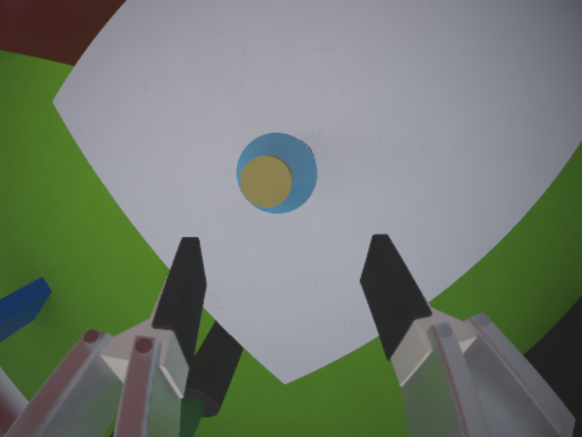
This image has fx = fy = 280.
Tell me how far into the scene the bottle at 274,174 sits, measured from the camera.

6.2 inches

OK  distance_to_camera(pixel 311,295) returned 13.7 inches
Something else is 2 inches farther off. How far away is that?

15.7 inches

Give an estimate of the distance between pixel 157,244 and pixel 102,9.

19.9 inches

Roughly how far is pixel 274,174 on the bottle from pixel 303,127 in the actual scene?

6.4 inches

